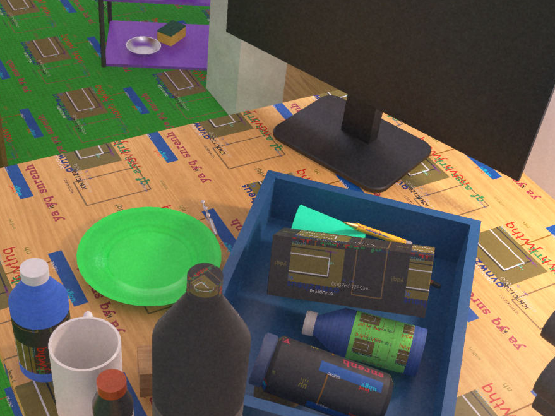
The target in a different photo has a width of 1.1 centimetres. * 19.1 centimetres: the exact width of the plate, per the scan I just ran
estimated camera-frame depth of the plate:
114.9 centimetres
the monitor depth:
121.7 centimetres
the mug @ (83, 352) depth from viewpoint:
96 centimetres
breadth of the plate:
19.1 centimetres
